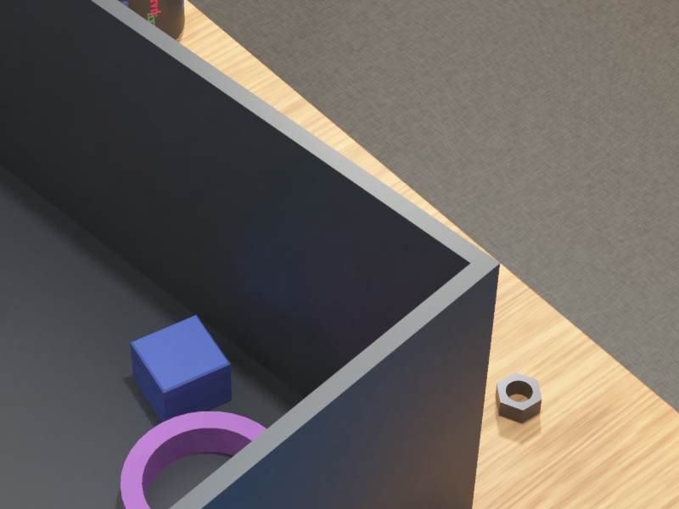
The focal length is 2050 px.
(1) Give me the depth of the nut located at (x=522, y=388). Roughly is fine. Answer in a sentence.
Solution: The range from the camera to the nut located at (x=522, y=388) is 50 inches.
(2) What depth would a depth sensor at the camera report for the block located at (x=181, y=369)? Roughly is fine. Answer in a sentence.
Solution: The z-distance from the camera to the block located at (x=181, y=369) is 48 inches.
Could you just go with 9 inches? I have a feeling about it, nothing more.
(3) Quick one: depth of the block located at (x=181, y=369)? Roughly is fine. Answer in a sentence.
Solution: The scene depth at the block located at (x=181, y=369) is 48 inches.
